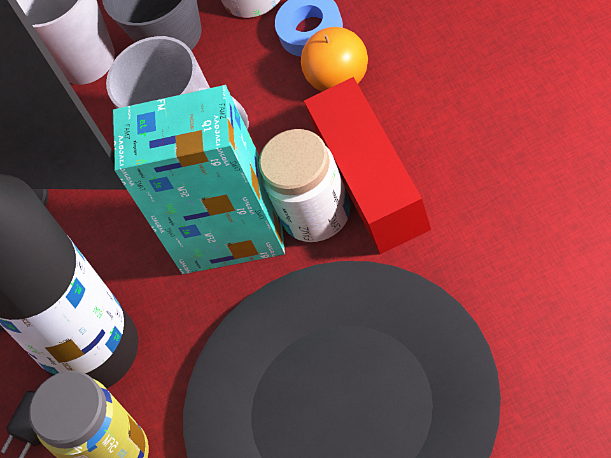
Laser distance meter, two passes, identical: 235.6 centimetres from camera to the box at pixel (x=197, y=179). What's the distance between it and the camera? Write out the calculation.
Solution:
Depth: about 235.6 cm (your figure)
So the depth is 235.6 cm.
